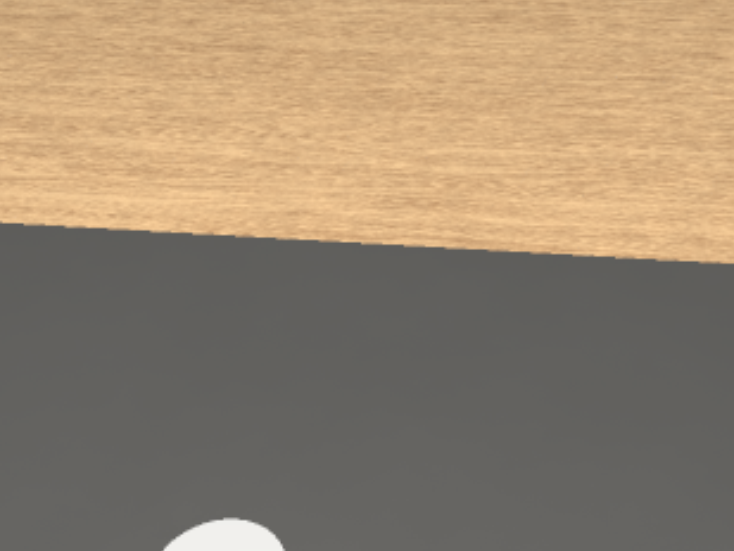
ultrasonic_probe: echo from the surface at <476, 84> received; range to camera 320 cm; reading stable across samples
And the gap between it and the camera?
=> 320 cm
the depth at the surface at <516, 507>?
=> 55 cm
